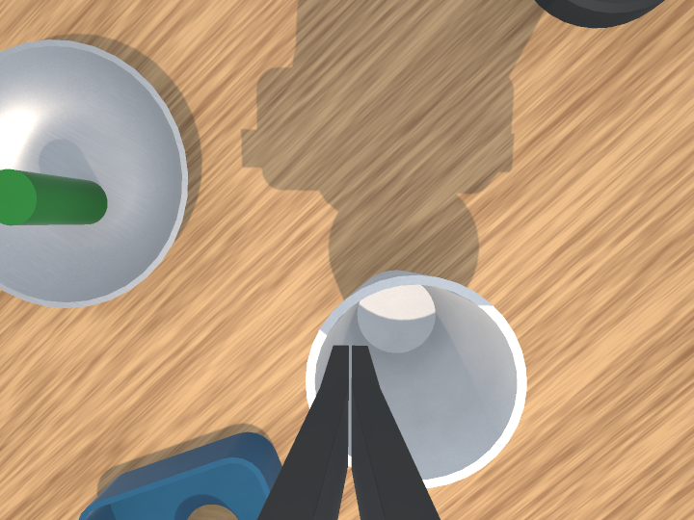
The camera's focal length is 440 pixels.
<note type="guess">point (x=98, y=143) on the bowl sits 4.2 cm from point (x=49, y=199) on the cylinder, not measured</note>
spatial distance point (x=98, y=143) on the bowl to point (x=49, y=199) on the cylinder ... 5.6 cm.
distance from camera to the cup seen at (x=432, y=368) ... 21.4 cm.
